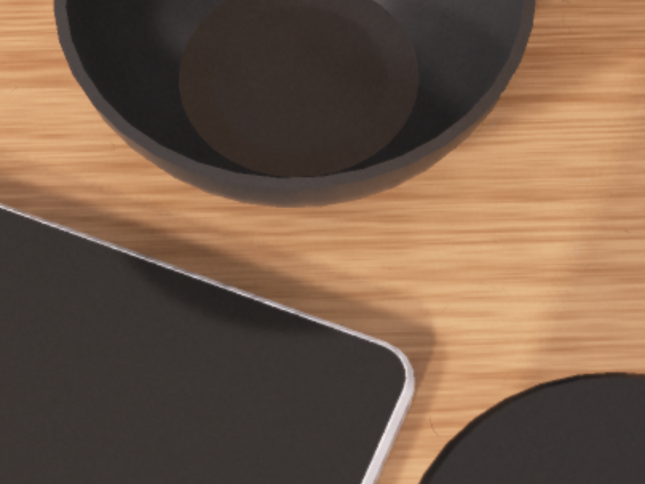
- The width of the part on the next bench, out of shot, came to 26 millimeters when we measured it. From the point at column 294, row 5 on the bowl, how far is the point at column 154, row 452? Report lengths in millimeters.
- I get 134 millimeters.
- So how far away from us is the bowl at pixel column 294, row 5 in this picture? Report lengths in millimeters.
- Roughly 556 millimeters.
